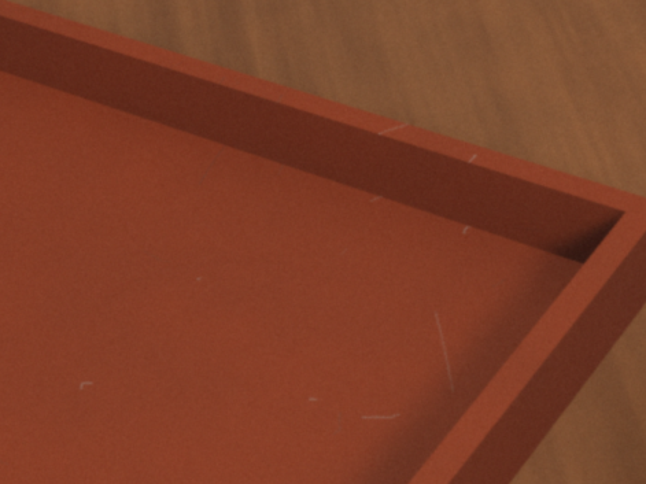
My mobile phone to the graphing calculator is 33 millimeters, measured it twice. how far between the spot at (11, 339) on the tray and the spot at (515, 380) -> 101 millimeters
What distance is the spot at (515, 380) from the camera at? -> 370 millimeters
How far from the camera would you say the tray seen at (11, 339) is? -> 409 millimeters
